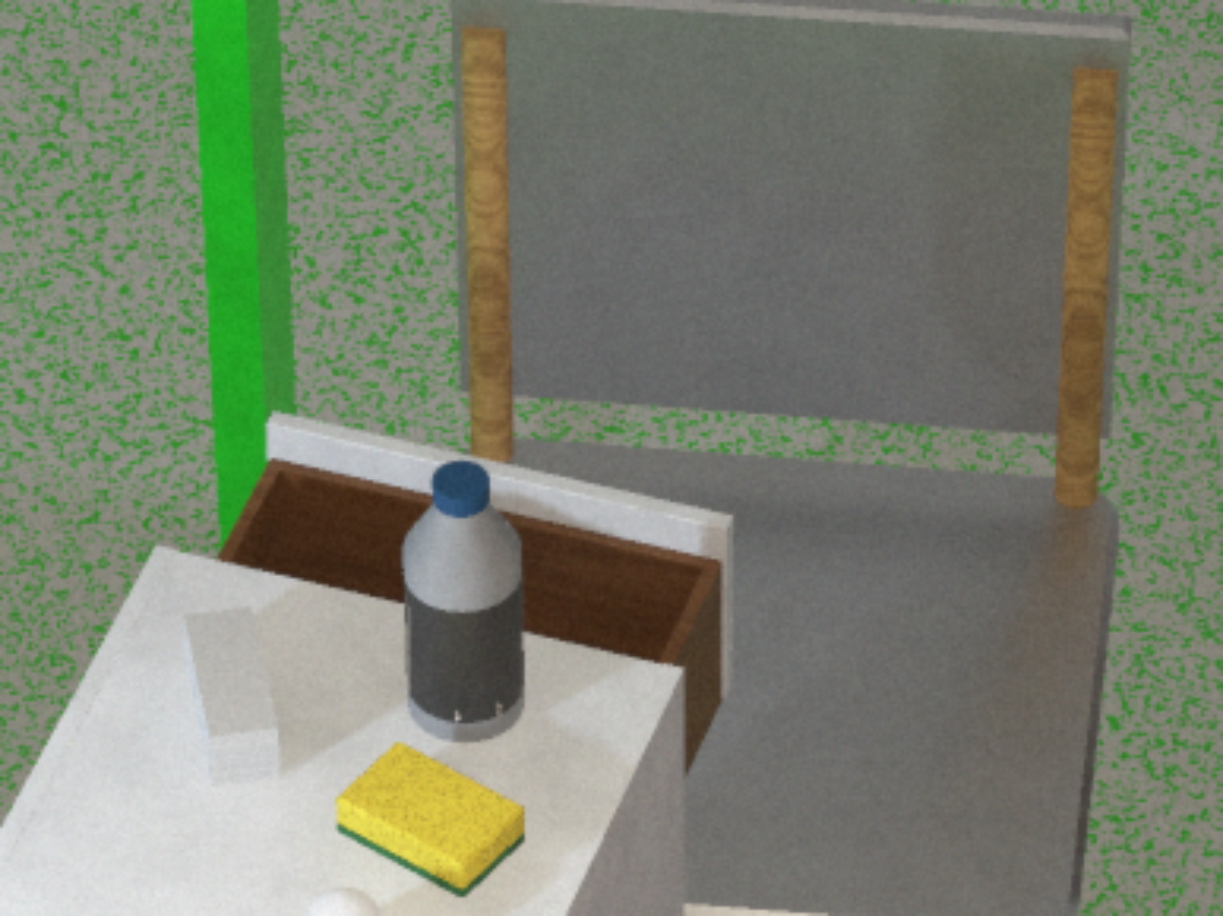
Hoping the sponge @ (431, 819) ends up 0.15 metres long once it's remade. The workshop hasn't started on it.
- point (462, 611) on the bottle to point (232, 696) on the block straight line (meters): 0.14
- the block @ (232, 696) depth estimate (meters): 4.43
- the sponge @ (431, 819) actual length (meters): 0.09
